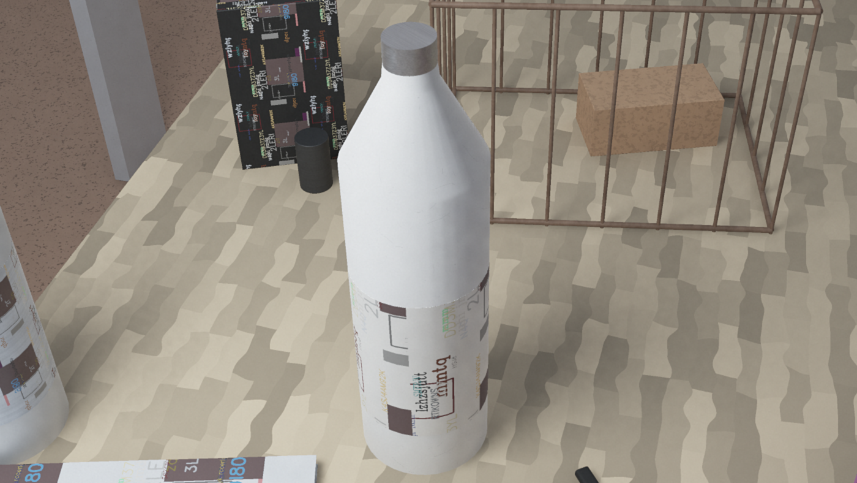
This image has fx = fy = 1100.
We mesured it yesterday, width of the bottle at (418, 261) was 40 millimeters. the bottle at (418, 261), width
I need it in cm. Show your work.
True size = 4.0 cm (as stated)
No estimate is needed, so the answer is 4.0 cm.
